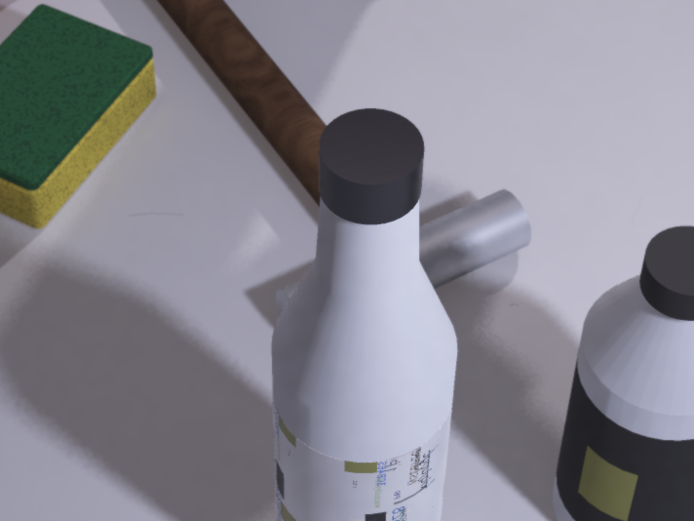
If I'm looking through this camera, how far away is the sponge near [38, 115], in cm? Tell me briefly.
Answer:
In camera coordinates, the sponge near [38, 115] has a depth of 81.3 cm.
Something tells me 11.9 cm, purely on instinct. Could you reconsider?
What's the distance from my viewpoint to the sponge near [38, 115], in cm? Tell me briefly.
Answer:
The camera is separated from the sponge near [38, 115] by 81.3 cm.
